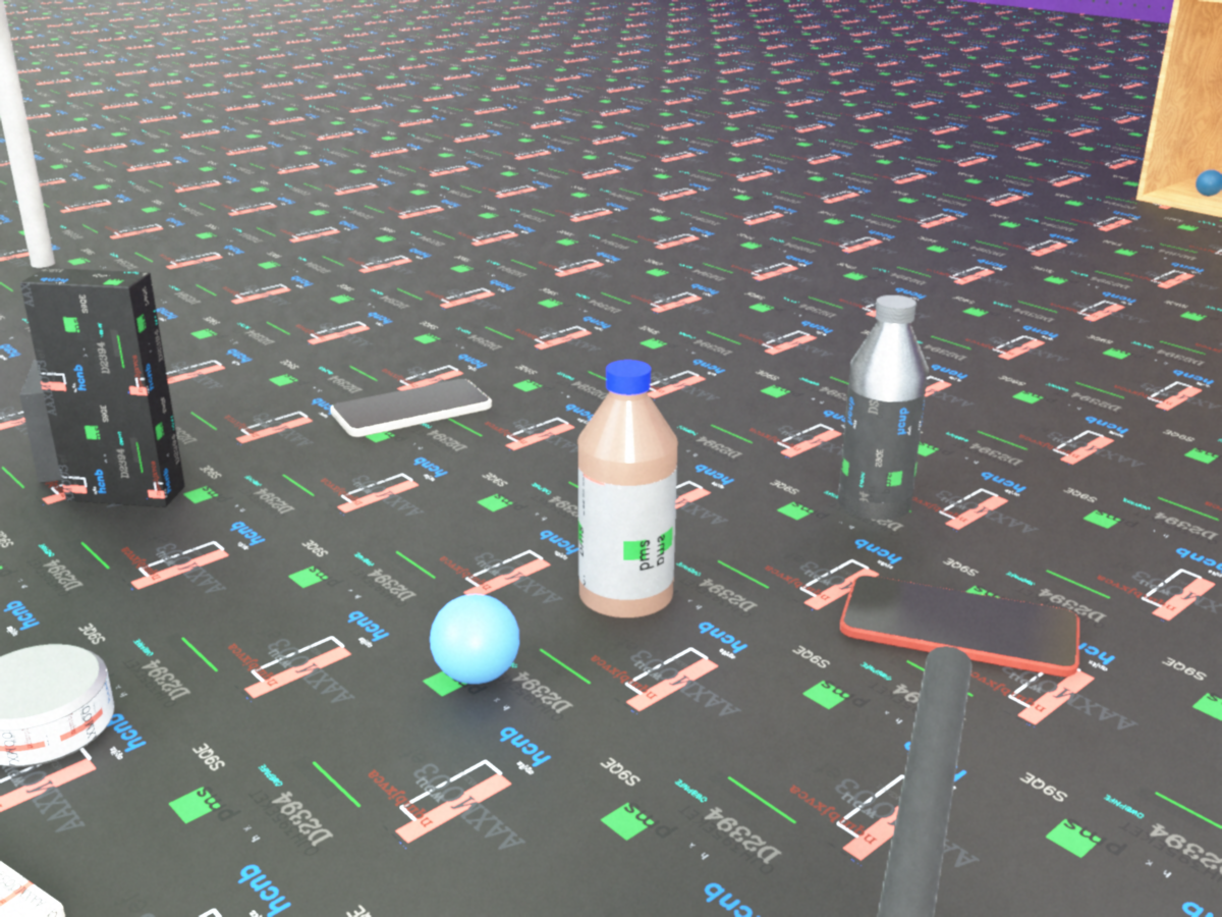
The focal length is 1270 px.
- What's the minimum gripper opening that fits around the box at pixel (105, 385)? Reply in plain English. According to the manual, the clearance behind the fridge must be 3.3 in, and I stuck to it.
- 3.8 in wide.
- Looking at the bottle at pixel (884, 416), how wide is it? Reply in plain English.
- 2.3 in, roughly.
